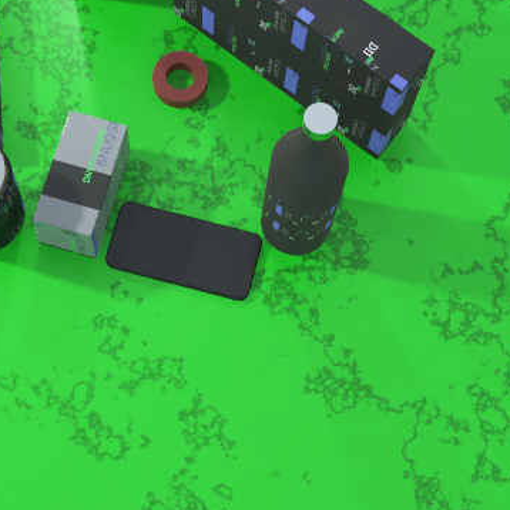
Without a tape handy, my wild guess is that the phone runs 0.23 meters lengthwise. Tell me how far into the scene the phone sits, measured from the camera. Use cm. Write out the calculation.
Actual span ≈ 15.5 cm
Endpoints: (113, 233), (254, 268)
Span in pixels = √((254 − 113)² + (268 − 233)²) = 145 px
Focal length ≈ 1460 px
Depth = focal length × actual span / span in pixels = 1460 × 15.5 / 145 = 156.1 cm
